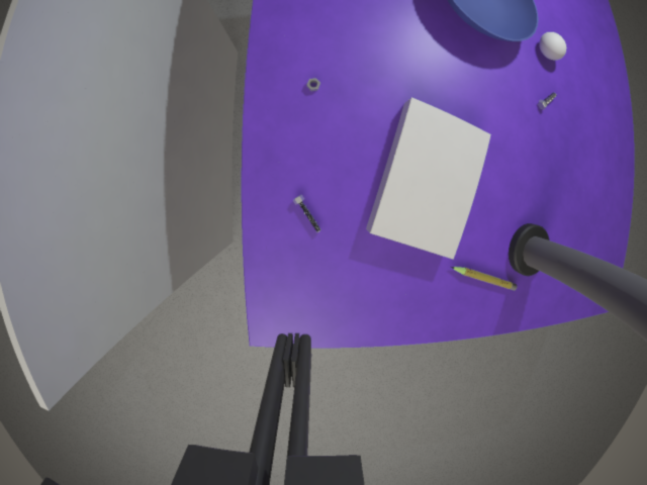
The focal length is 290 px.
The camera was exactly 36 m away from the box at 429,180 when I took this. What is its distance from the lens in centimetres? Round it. That 36 m doesn't fit this picture. I'd estimate 36 cm.
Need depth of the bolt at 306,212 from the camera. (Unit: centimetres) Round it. ~39 cm
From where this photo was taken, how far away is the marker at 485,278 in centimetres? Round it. ~42 cm
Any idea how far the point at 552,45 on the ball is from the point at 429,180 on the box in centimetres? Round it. ~36 cm
